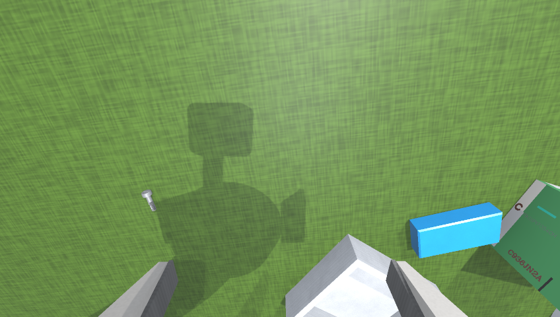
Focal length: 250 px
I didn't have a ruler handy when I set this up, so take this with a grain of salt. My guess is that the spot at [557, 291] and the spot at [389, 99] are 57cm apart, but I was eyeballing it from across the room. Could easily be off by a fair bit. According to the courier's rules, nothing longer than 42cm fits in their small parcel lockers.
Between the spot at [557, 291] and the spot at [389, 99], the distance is 18cm.
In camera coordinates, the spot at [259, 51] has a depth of 17cm.
